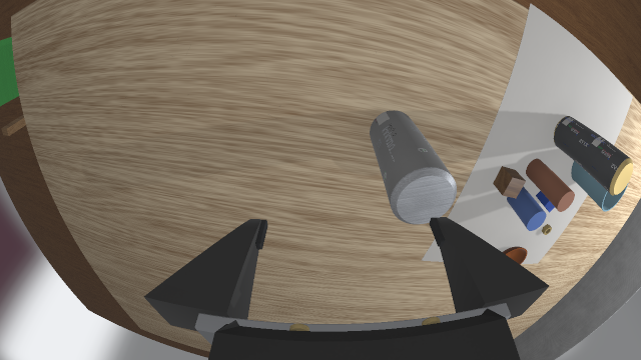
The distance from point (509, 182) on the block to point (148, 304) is 0.92 meters.
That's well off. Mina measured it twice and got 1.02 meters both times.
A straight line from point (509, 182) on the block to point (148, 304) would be 1.02 meters long.
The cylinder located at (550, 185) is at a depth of 0.28 meters.
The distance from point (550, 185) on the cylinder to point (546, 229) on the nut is 0.21 meters.
